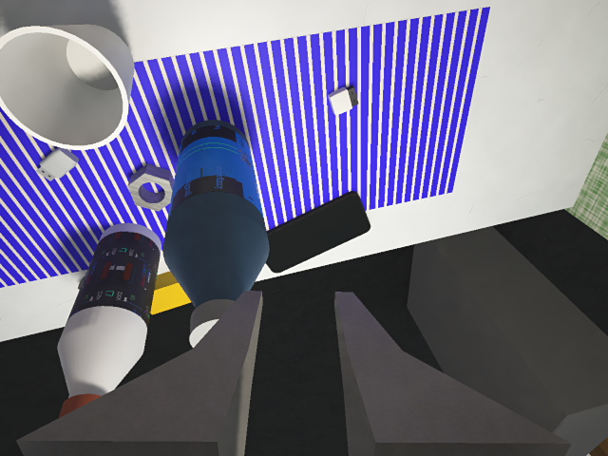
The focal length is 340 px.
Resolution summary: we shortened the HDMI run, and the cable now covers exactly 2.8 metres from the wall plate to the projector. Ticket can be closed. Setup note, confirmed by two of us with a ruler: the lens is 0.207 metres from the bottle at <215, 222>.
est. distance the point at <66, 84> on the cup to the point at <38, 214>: 0.155 metres
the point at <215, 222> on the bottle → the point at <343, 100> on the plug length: 0.198 metres
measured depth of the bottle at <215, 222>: 0.207 metres
